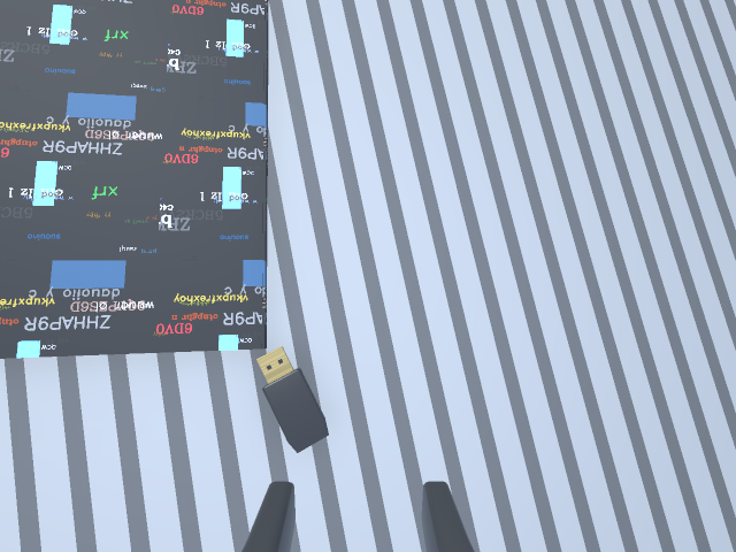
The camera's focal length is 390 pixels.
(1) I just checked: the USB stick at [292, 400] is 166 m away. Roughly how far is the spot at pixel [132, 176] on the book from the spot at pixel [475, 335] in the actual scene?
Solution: 173 mm
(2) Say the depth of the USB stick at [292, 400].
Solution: It looks closer to 166 mm, so I'd double-check that 166 m.
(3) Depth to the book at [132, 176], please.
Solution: 171 mm
